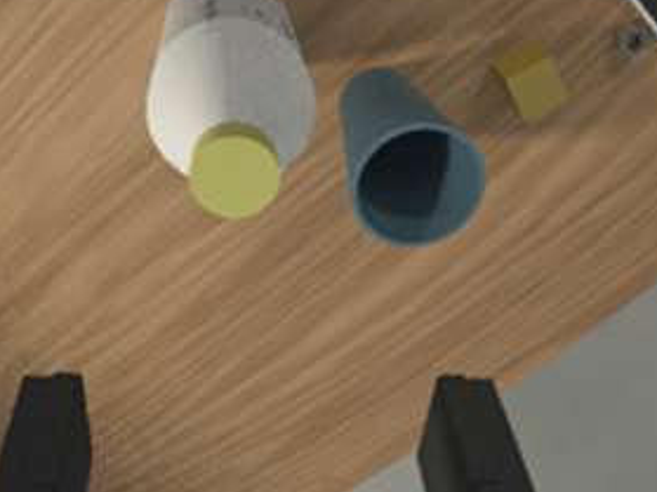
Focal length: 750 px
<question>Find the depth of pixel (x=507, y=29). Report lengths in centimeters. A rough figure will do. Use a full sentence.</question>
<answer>The z-distance from the camera to pixel (x=507, y=29) is 43 cm.</answer>
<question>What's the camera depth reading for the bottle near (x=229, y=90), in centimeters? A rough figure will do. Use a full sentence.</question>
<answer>The bottle near (x=229, y=90) is at a depth of 26 cm.</answer>
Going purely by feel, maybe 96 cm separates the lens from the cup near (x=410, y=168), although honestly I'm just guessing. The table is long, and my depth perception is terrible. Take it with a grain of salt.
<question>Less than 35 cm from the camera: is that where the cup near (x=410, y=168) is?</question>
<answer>No</answer>
